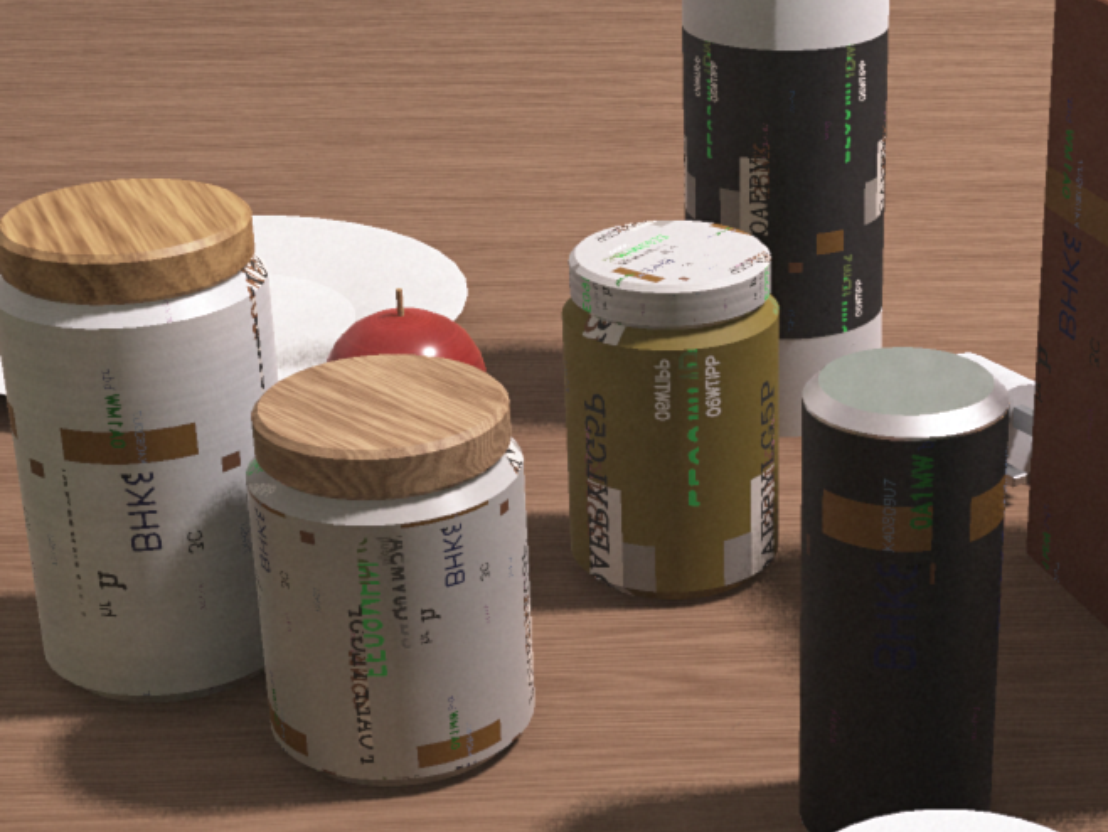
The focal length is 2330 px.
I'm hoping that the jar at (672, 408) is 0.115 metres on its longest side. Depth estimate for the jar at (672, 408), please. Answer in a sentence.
The jar at (672, 408) sits about 0.732 metres away.
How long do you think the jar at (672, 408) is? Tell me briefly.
Around 0.124 metres long.
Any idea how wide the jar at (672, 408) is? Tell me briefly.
0.068 metres, roughly.
